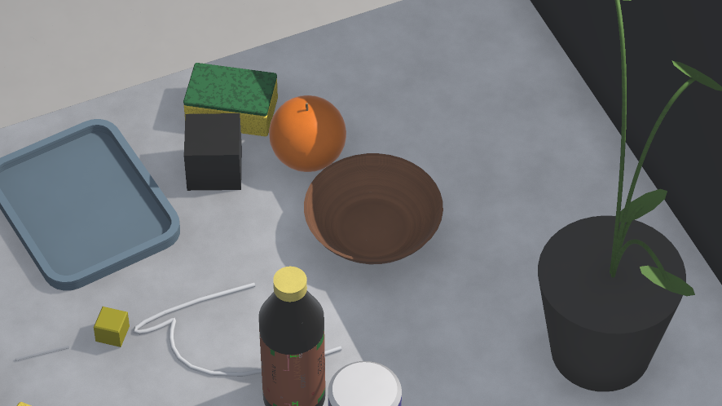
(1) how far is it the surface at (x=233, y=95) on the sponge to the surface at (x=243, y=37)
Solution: Approx. 1.06 m.
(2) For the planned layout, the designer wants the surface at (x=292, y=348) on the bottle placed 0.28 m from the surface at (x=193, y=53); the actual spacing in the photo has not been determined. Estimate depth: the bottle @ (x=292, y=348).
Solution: Approx. 2.07 m.
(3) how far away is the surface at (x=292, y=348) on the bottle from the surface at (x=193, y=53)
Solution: Approx. 1.39 m.
